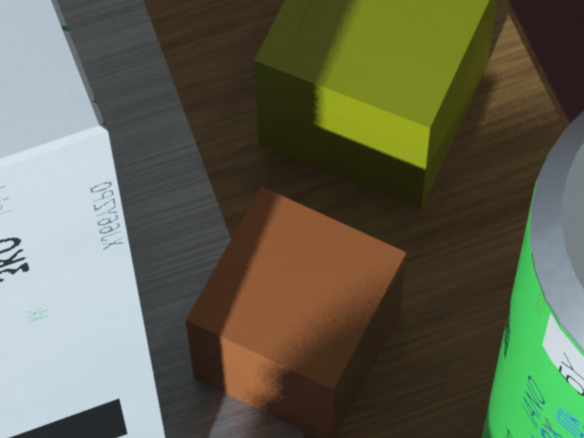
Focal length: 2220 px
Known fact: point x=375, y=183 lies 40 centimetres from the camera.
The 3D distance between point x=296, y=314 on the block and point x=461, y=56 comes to 5.4 centimetres.
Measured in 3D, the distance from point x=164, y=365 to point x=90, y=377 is 7.9 centimetres.
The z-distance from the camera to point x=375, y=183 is 40 centimetres.
